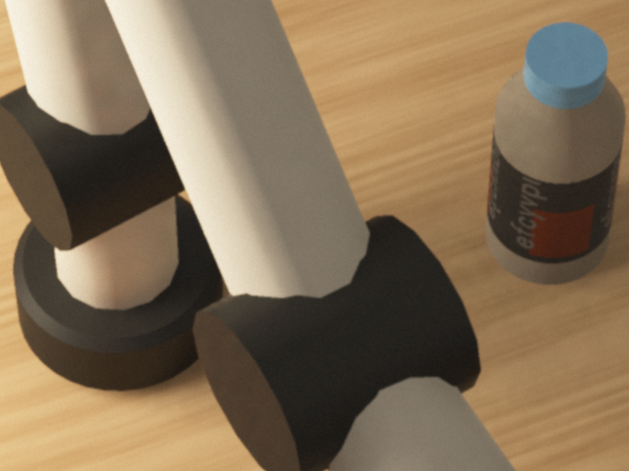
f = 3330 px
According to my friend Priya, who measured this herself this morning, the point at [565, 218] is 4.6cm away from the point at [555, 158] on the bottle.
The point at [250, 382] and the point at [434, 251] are 39.6cm apart.
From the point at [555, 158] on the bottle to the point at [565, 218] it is 4.6cm.
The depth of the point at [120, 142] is 142.7cm.
